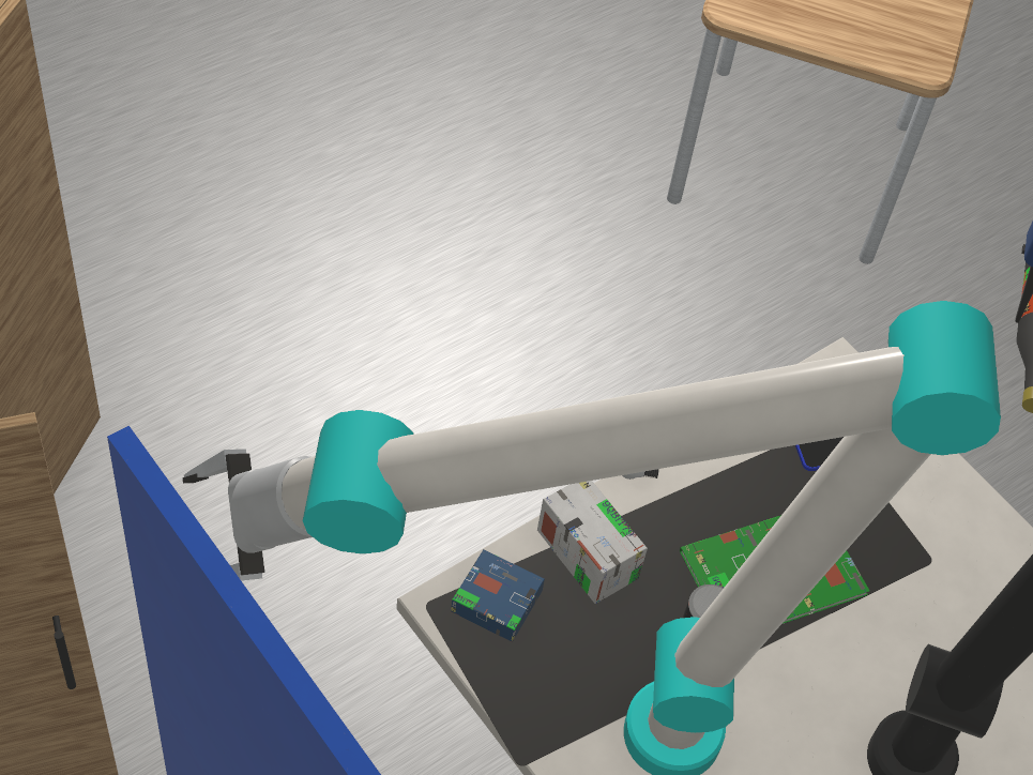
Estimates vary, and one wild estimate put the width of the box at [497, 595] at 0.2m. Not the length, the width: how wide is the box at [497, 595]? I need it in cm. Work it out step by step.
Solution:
Depth ≈ 197.3 cm
Opposite edges: (466, 579), (529, 611)
Size in pixels = √((529 - 466)² + (611 - 579)²) = 71 px
Focal length ≈ 1730 px
True size = depth × size in pixels / focal length = 197.3 × 71 / 1730 = 8.1 cm
